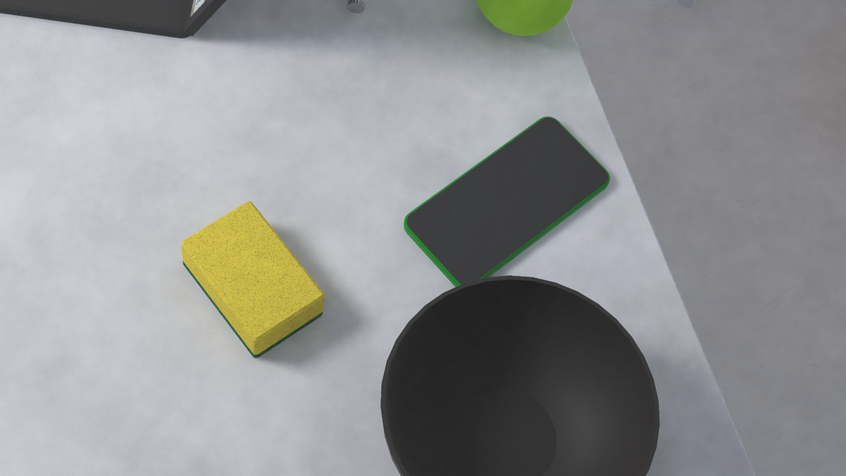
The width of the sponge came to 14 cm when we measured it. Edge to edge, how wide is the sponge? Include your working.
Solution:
Physical size ≈ 14.0 cm, as given
Answer: 14.0 cm
